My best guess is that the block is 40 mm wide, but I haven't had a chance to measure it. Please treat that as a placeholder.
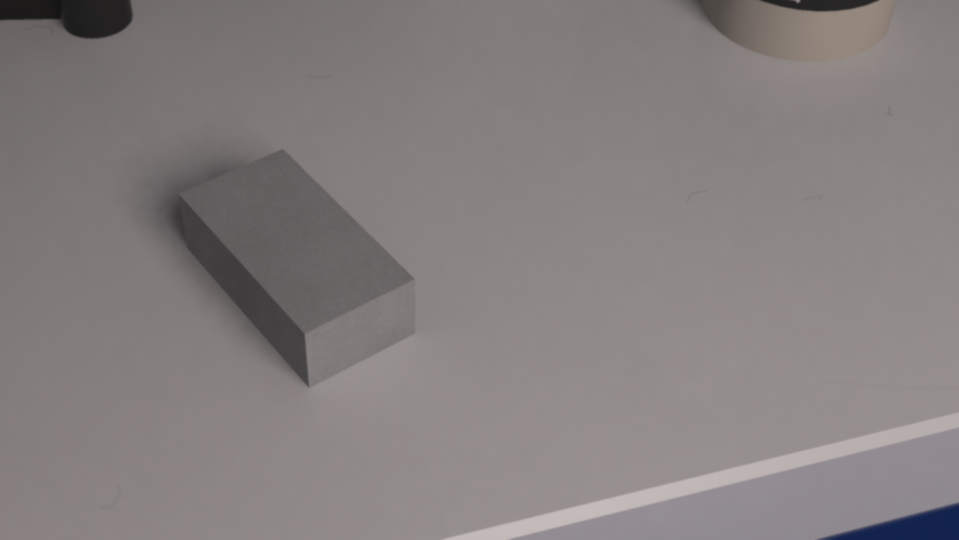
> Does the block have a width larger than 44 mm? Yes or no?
No.
